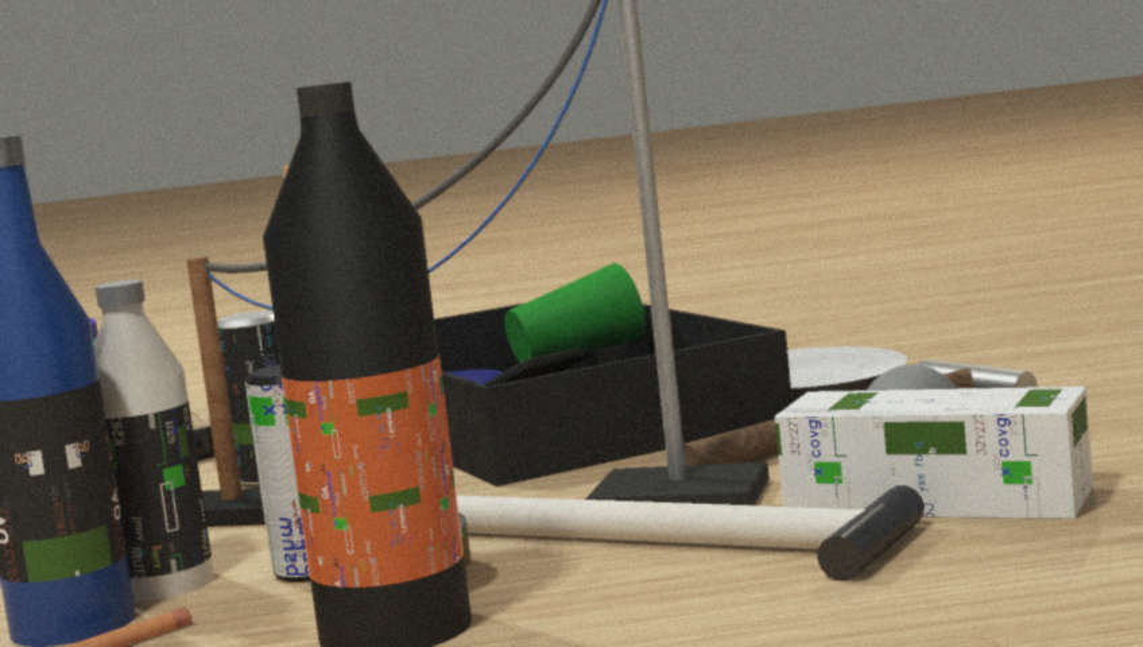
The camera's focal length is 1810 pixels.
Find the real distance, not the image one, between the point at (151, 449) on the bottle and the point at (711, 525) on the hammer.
0.354 m.

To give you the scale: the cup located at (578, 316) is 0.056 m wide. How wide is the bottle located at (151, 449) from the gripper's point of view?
0.054 m.

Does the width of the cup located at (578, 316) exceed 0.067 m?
No.

